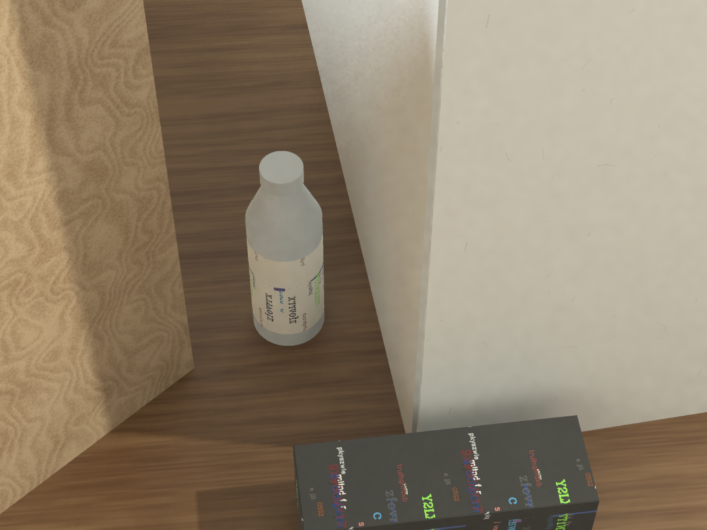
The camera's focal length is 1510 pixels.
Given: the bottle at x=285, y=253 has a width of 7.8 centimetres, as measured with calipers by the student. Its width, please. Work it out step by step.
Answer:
True size = 7.8 cm (as stated)
Answer: 7.8 cm
